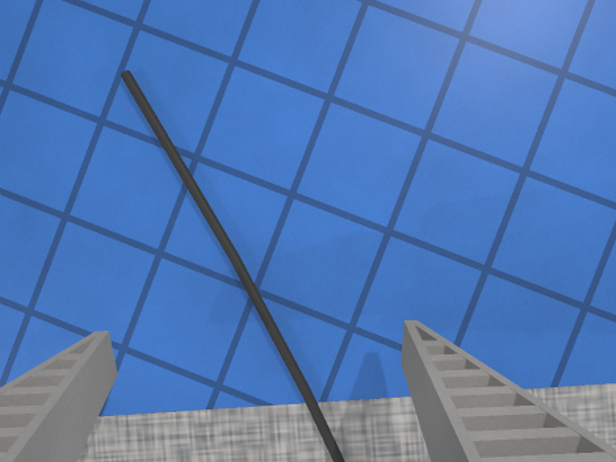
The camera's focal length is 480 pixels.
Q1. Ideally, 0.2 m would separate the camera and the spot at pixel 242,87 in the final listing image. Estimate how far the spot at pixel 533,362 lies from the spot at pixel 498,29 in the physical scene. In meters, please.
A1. Roughly 0.11 m.

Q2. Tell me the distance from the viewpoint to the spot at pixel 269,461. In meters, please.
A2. Its depth is about 0.158 m.

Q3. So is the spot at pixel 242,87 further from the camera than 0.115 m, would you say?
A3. yep

